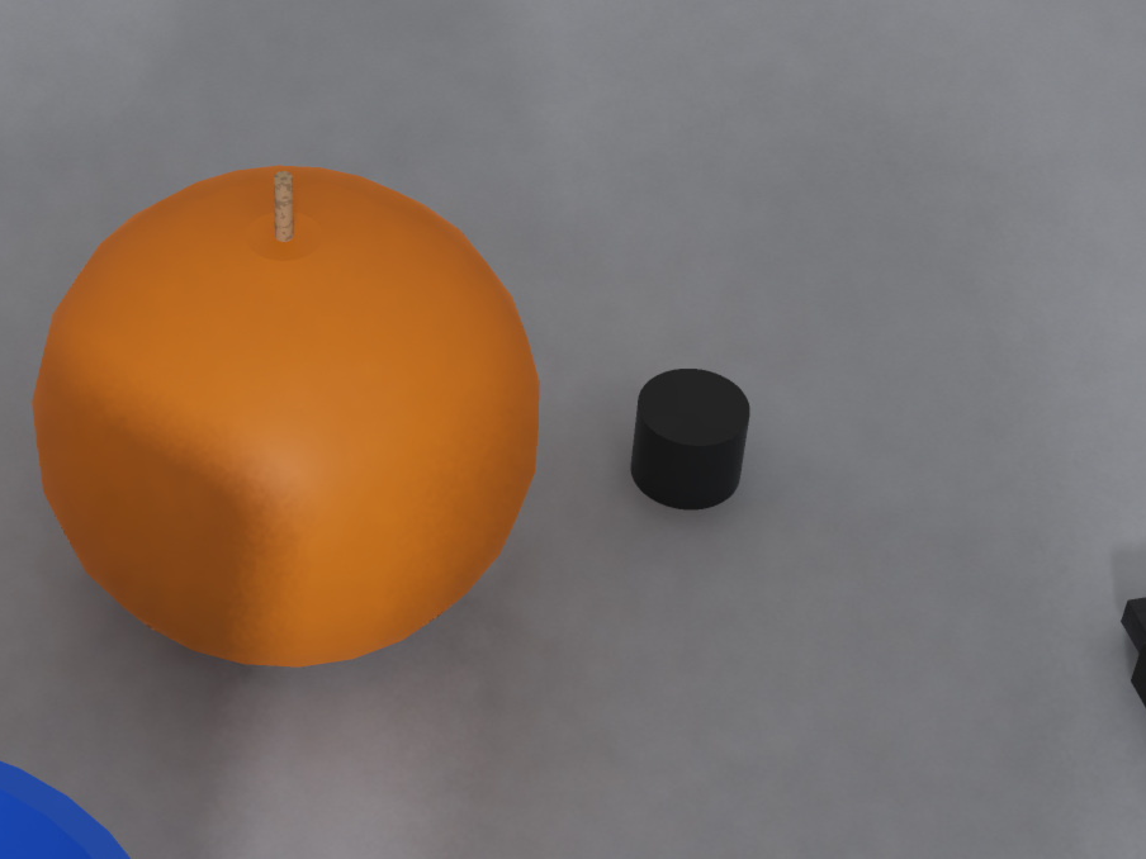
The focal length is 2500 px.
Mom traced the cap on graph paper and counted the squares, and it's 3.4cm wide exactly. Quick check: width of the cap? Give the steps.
Physical span = 3.4 cm (given)
There's nothing to calculate: the width is 3.4 cm.
